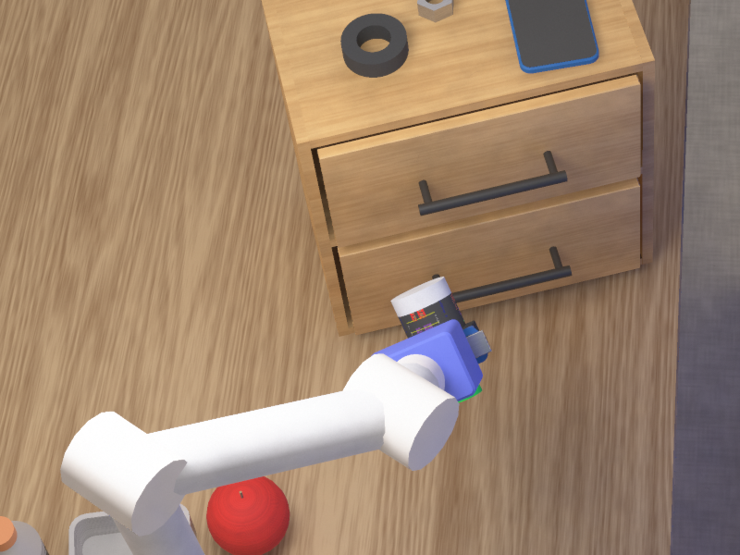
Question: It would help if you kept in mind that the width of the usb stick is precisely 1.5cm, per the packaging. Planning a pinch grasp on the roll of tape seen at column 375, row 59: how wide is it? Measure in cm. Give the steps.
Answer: Depth ≈ 193.0 cm
Opposite edges: (342, 50), (407, 40)
Apparent span = √((407 - 342)² + (50 - 40)²) = 66 px
Focal length ≈ 2110 px
Real span = depth · apparent span / focal length = 193.0 · 66 / 2110 = 6.0 cm
